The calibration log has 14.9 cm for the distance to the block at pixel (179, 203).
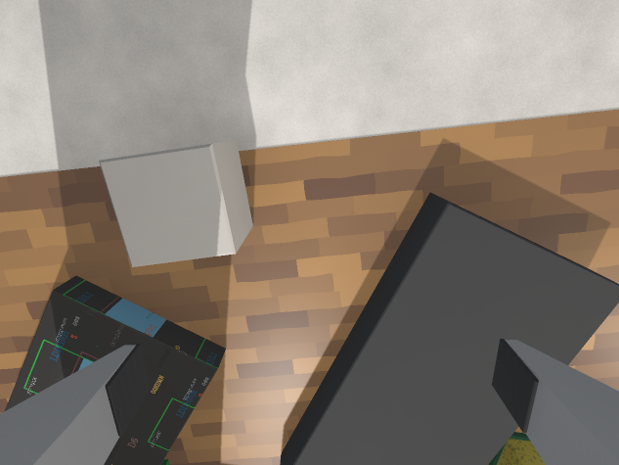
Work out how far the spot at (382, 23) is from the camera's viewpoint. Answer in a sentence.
In camera coordinates, the spot at (382, 23) has a depth of 17.2 cm.

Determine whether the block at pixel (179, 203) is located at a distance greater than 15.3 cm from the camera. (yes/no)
No

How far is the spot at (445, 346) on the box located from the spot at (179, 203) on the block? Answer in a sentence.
The segment joining the spot at (445, 346) on the box and the spot at (179, 203) on the block has a length of 15.7 cm.

